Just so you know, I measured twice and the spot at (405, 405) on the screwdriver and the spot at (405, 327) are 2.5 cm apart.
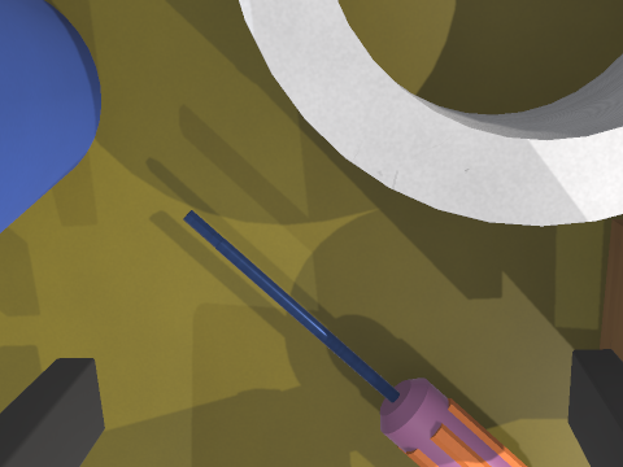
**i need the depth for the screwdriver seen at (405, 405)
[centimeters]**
It's 20.1 cm away.

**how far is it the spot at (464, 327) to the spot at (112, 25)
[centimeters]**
It comes to 13.7 cm.

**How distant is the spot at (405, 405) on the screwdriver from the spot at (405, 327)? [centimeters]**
Using the given value, 2.5 cm.

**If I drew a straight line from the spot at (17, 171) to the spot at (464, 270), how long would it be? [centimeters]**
I get 12.8 cm.

